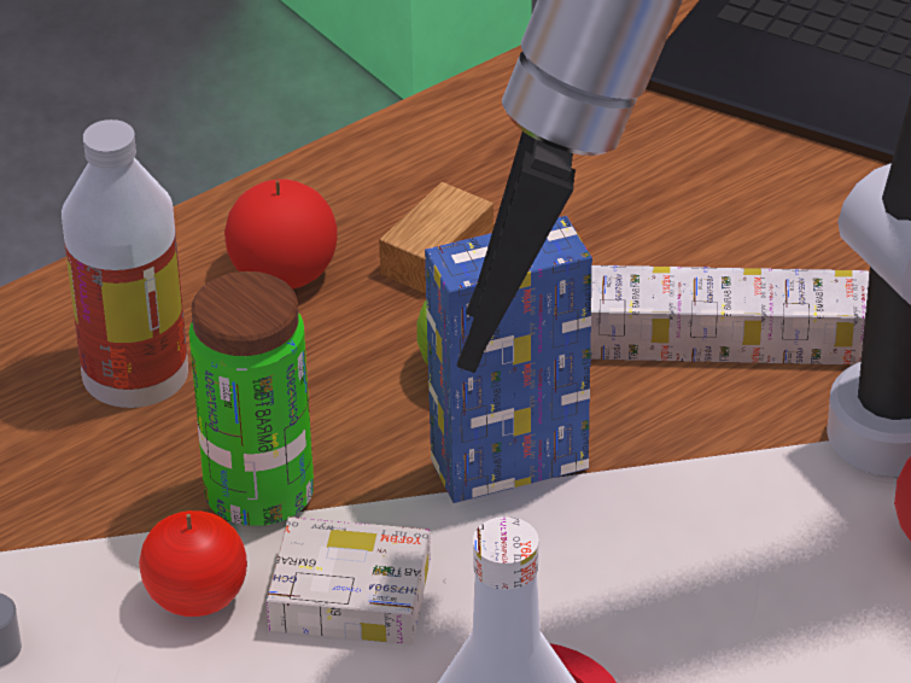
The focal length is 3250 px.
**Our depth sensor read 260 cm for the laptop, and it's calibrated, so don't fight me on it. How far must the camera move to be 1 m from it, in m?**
1.6 m.

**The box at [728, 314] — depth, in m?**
About 2.34 m.

